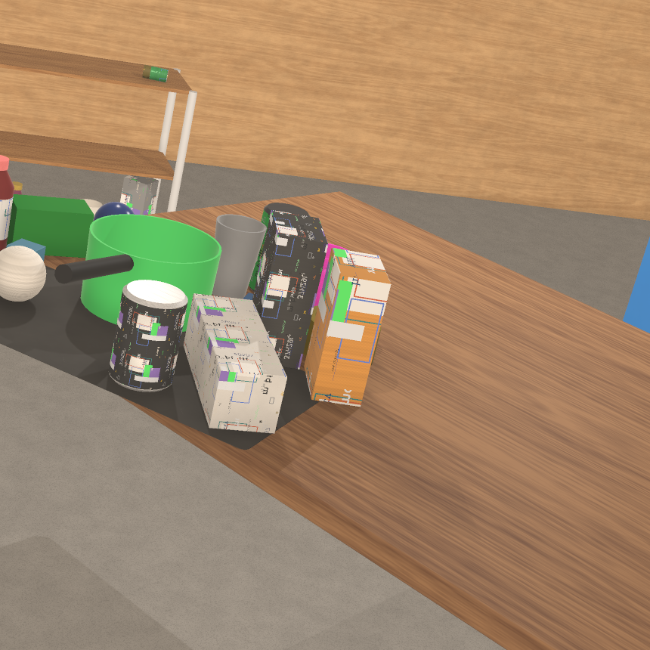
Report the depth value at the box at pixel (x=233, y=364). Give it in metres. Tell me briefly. I'd estimate 1.47 m.
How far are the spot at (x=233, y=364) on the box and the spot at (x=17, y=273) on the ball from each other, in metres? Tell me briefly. ~0.34 m
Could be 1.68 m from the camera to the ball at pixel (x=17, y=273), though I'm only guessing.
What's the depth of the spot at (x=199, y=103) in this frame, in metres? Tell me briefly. Roughly 5.2 m from the viewpoint.
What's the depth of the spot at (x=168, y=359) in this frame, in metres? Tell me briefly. It's about 1.52 m away.
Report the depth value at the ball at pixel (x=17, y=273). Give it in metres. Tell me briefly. The camera is 1.64 m from the ball at pixel (x=17, y=273).
